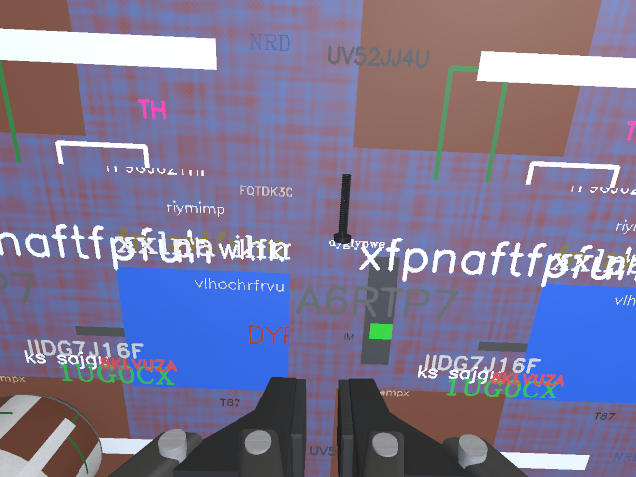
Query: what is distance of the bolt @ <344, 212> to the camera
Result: 0.155 metres
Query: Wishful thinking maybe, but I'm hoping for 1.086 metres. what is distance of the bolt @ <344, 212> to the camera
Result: 0.155 metres
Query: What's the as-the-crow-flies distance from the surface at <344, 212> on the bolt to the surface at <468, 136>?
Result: 0.058 metres
